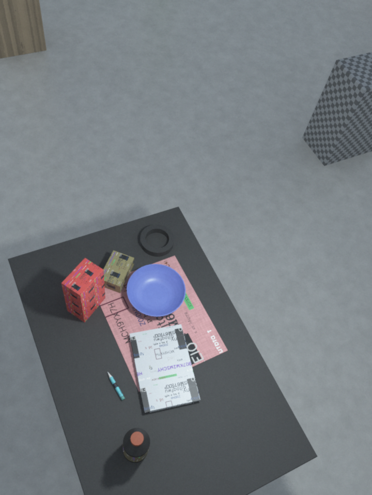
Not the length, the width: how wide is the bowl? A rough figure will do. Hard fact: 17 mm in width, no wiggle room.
17 mm can't be right. It looks like about 17 cm.

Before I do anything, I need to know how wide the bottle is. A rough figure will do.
6 cm

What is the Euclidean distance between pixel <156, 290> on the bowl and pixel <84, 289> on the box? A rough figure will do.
28 cm

